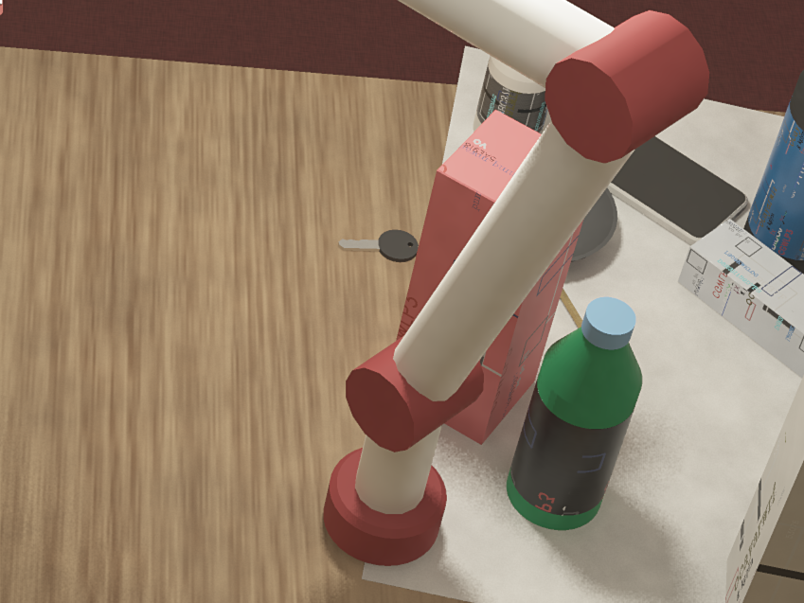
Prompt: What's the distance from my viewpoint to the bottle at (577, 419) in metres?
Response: approx. 1.49 m

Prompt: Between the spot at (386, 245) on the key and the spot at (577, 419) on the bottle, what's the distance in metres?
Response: approx. 0.27 m

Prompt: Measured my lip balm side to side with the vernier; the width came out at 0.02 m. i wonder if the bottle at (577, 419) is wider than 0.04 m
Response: yes

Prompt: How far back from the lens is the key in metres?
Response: approx. 1.7 m

